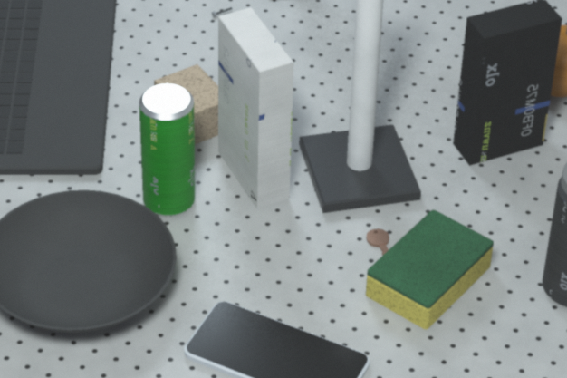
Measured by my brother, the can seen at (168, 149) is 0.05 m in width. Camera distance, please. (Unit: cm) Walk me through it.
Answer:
Real span ≈ 5.0 cm (your figure)
Opposite edges: (141, 151), (194, 149)
Span in pixels = √((194 − 141)² + (151 − 149)²) = 53 px
Focal length ≈ 1810 px
Depth = focal length × real span / span in pixels = 1810 × 5.0 / 53 = 170.8 cm
